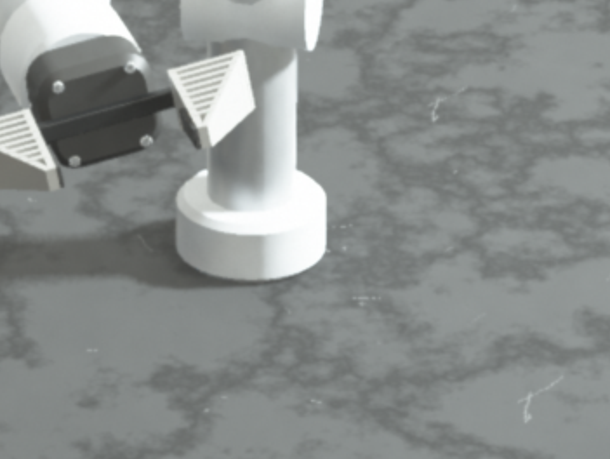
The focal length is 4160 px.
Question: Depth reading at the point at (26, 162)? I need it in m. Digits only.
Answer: 1.83

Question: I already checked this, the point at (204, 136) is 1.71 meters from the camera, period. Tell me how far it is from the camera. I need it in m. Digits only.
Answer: 1.71

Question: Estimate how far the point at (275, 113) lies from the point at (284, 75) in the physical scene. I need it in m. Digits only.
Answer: 0.02

